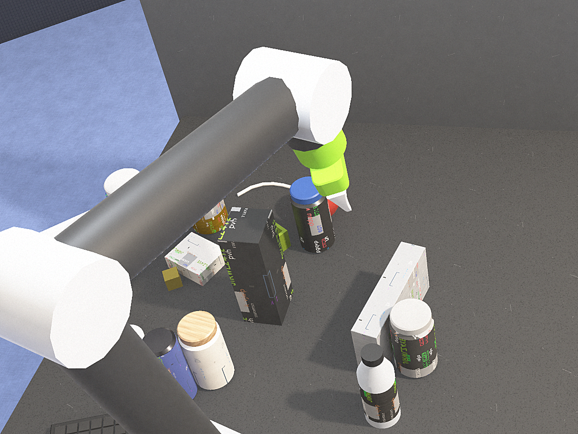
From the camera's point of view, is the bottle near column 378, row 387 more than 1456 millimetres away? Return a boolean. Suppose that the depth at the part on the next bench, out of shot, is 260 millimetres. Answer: False.
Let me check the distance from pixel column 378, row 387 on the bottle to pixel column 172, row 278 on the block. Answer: ~471 millimetres
